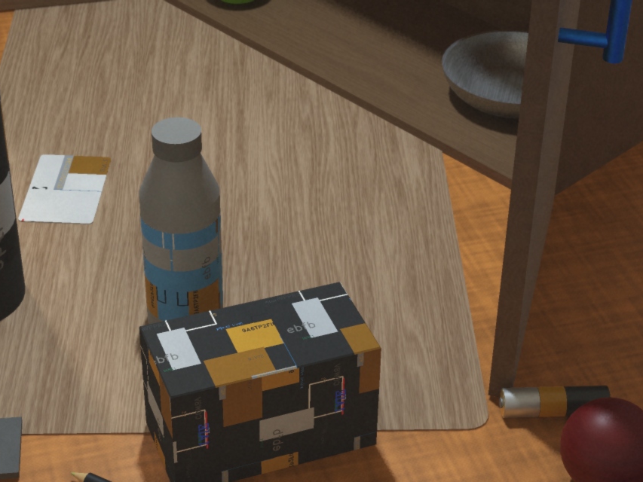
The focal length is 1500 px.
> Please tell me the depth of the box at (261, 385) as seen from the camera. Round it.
approximately 83 cm
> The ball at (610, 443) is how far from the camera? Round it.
approximately 83 cm
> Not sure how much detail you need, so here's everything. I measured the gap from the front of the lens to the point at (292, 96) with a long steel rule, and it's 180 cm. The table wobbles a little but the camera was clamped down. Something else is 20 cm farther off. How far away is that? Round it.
200 cm
